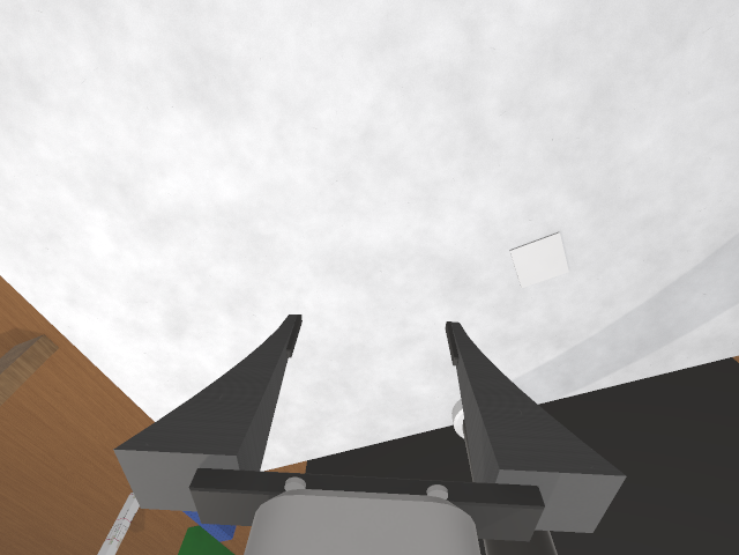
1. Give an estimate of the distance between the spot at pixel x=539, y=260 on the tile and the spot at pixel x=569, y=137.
0.129 m
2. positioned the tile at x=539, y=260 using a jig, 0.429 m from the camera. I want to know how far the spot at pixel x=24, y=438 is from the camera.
2.151 m
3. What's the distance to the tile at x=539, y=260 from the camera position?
0.429 m
